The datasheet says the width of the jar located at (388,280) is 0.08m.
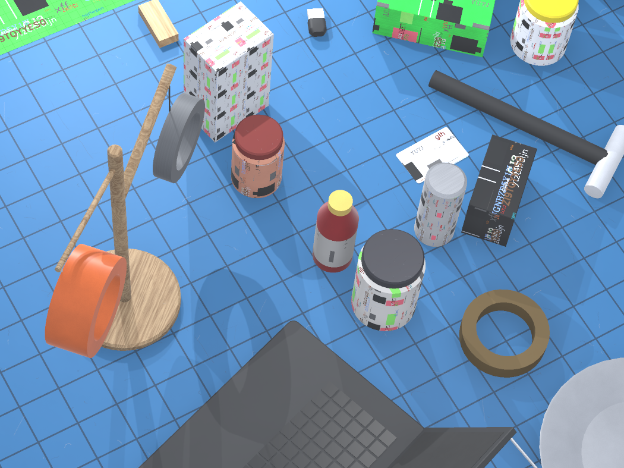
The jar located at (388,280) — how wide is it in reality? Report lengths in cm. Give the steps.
Physical size = 8.0 cm (given)
No estimate is needed, so the answer is 8.0 cm.
